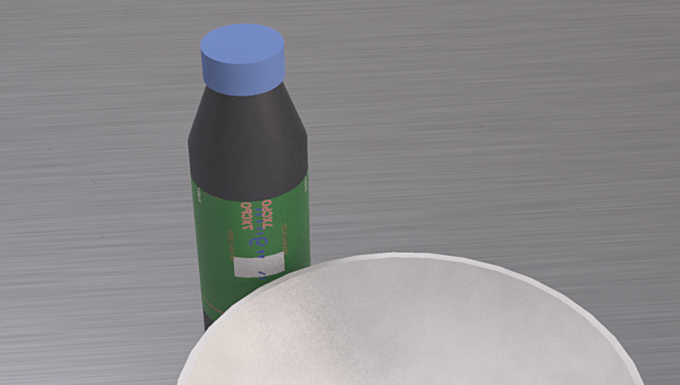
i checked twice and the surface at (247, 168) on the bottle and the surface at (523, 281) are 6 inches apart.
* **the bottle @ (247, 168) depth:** 24 inches
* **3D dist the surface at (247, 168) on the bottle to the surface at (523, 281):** 6 inches
